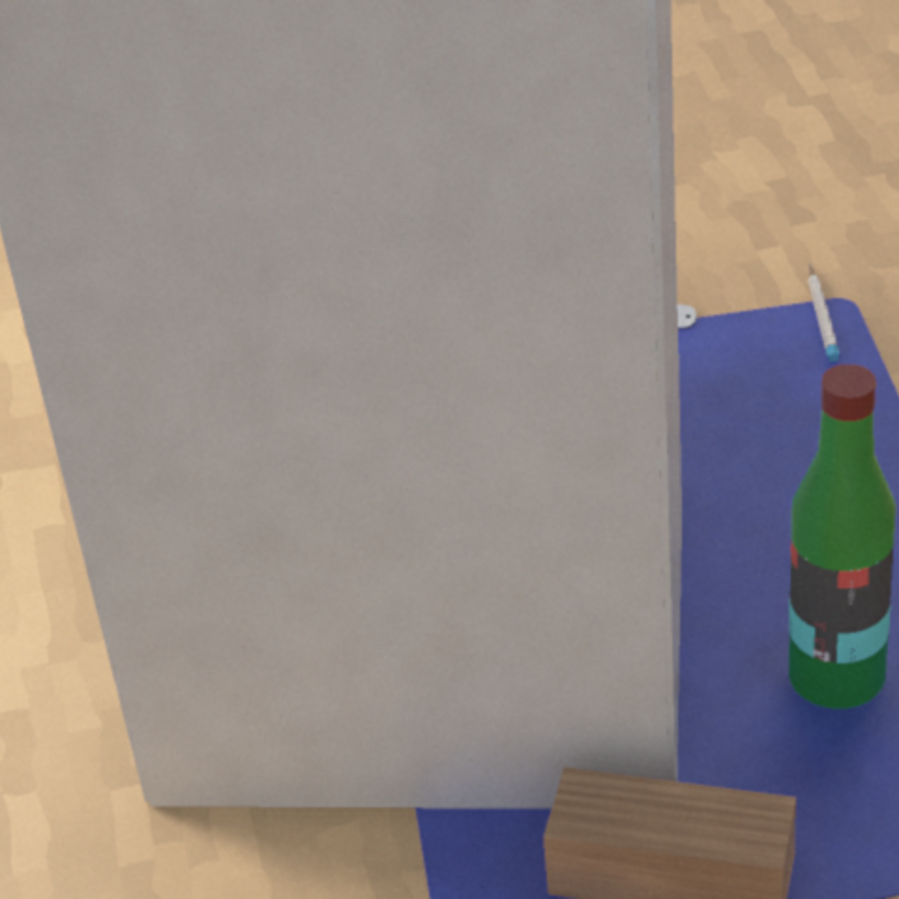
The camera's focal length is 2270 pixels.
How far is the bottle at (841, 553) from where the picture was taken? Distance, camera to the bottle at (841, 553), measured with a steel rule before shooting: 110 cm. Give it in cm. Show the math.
Distance from the camera ~ 110.0 cm (from the question)
So the depth is 110.0 cm.
